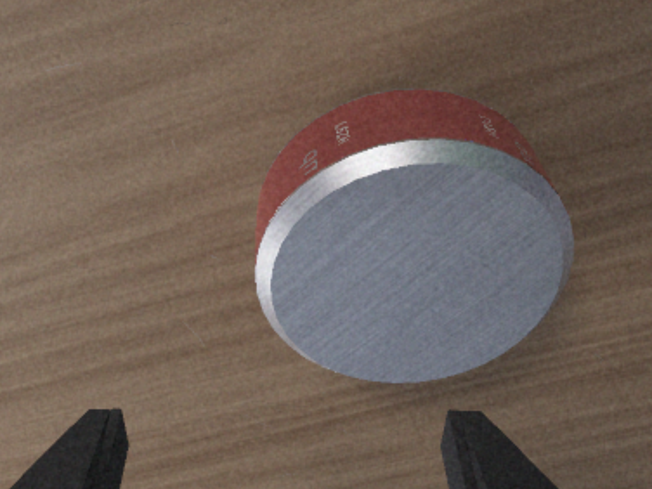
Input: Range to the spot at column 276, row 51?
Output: 18.5 cm.
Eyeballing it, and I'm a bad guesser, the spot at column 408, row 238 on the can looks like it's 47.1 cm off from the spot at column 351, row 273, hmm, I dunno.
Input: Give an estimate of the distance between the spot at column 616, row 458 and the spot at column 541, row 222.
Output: 16.9 cm.
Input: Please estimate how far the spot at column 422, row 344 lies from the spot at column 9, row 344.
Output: 14.4 cm.
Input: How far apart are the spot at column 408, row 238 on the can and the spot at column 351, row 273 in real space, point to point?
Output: 1.8 cm.
